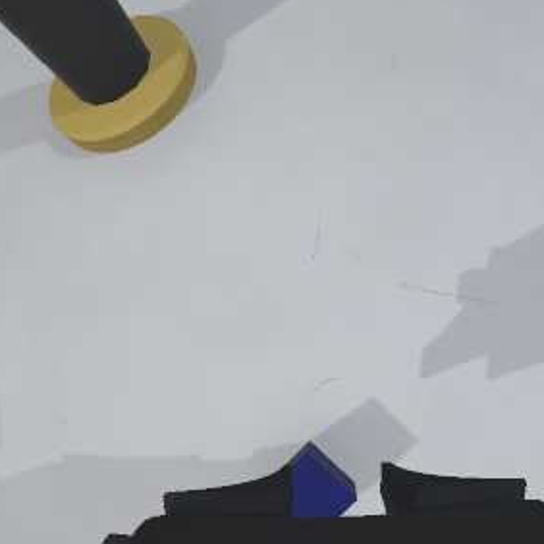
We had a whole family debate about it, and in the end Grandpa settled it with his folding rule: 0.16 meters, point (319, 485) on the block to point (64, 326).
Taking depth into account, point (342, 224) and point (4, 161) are 0.22 meters apart.
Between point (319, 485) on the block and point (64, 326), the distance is 0.16 meters.
